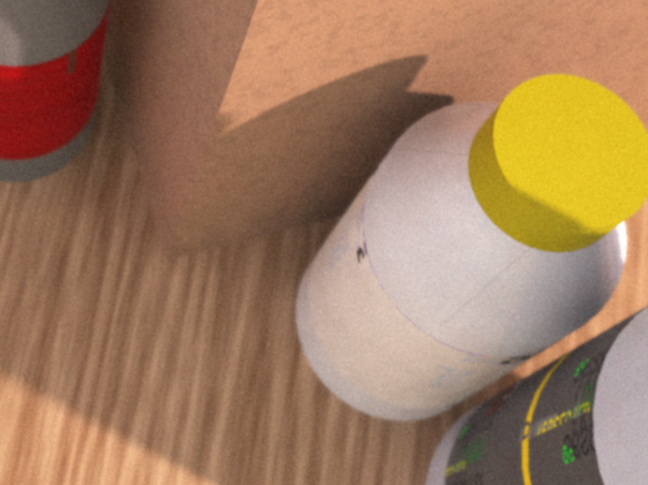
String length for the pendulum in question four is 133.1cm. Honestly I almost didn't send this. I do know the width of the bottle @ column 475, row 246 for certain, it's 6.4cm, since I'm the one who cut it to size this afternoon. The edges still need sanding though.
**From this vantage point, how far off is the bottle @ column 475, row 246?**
27.2cm

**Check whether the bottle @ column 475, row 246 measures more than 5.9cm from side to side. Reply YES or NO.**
YES

